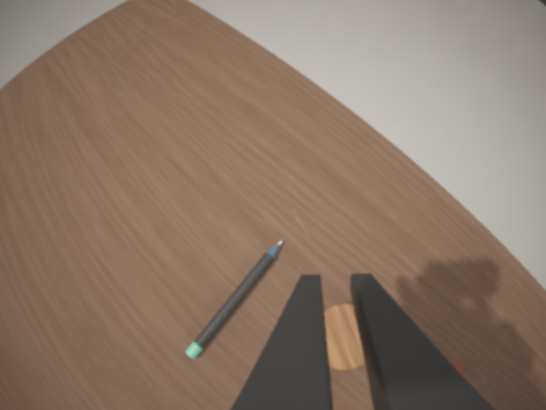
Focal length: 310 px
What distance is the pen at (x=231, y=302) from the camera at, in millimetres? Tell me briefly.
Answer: About 246 millimeters from the camera.
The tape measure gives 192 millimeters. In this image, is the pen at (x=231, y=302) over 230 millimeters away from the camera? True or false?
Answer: false
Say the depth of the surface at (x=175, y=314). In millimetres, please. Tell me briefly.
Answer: Depth: 194 millimeters.
